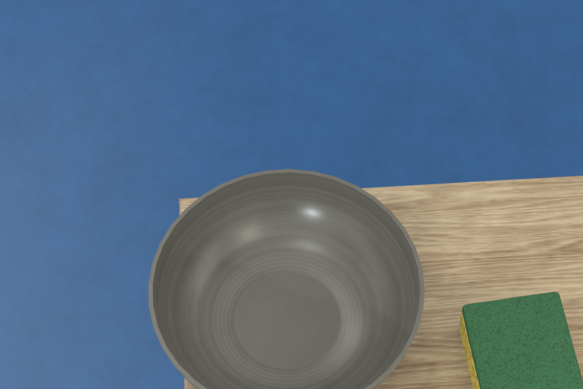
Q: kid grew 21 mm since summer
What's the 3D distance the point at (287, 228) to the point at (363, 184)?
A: about 898 mm
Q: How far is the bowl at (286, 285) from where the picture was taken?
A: about 1170 mm
